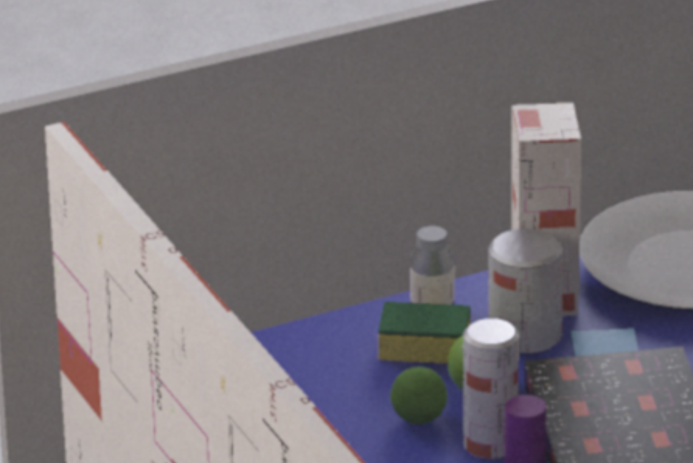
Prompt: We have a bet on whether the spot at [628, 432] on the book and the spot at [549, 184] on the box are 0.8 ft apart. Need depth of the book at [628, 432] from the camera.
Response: 13.1 ft

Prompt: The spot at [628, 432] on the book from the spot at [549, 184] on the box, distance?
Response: 1 ft

